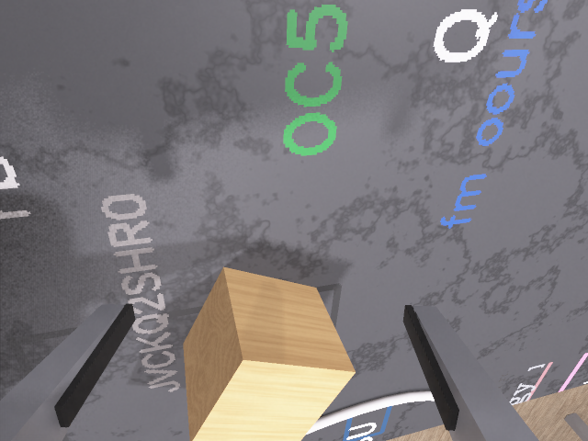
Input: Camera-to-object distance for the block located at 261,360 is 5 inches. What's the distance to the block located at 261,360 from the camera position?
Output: 5 inches
